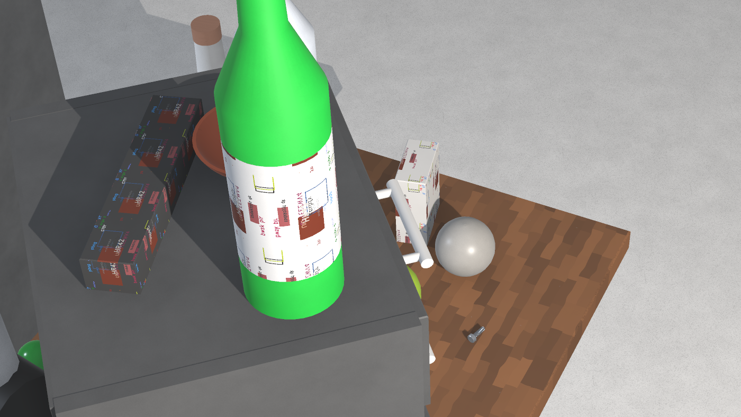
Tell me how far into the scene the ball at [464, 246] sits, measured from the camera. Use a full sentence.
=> The ball at [464, 246] is at a depth of 154.3cm.
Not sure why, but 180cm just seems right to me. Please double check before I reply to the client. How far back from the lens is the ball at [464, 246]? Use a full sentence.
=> Along the camera's viewing axis, the ball at [464, 246] is 154.3cm out.
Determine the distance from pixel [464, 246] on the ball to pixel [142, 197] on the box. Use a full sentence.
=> A string stretched from pixel [464, 246] on the ball to pixel [142, 197] on the box would measure 53cm.
